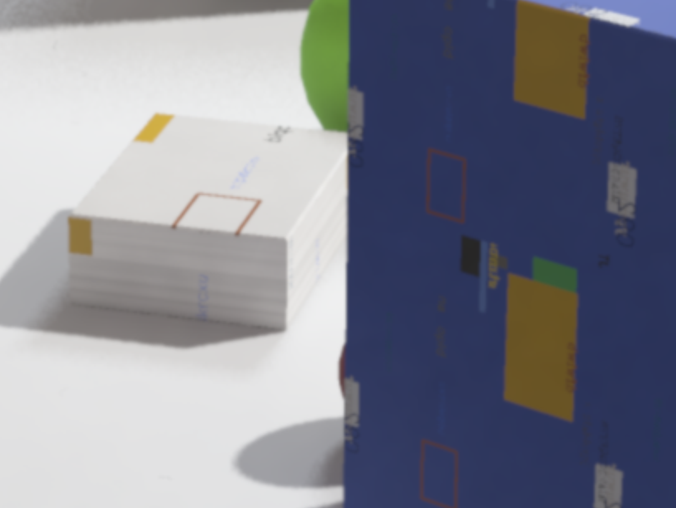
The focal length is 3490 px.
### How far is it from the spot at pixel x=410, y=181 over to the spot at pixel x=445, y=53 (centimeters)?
3.7 centimeters

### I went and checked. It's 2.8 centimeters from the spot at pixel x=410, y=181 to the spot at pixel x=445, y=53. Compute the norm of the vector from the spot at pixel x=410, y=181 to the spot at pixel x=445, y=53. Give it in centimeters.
2.8 centimeters

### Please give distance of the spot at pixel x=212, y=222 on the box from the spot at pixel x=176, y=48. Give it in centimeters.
17.4 centimeters

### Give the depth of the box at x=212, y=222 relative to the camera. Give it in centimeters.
78.8 centimeters

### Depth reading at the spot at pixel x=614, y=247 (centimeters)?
62.8 centimeters

